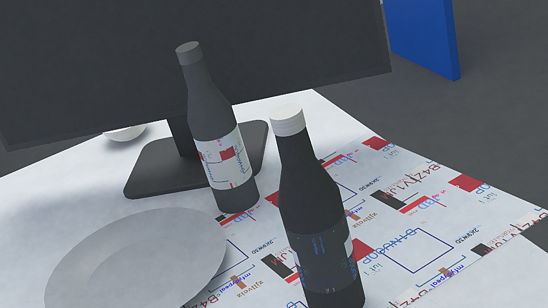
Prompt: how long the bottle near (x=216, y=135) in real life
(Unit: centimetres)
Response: 23.6

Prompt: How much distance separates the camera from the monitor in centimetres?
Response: 98.9

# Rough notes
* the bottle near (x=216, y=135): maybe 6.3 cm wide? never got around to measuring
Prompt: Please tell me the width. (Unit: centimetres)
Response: 5.8

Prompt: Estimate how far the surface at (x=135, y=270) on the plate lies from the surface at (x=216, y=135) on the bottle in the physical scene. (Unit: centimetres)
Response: 20.2

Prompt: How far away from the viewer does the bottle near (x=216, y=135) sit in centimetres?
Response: 86.9

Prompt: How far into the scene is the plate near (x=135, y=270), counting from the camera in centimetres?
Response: 89

